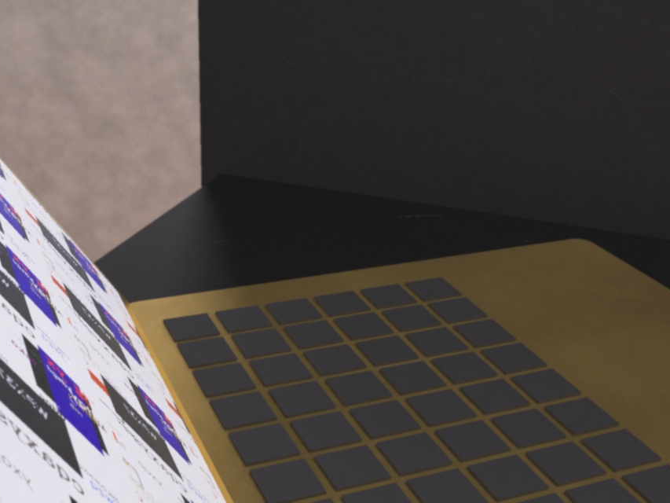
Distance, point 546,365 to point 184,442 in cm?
13.4 cm
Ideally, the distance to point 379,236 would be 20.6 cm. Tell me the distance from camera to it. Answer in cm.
46.6 cm
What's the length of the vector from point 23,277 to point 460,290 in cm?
20.4 cm
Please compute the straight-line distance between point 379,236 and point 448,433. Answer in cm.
18.4 cm
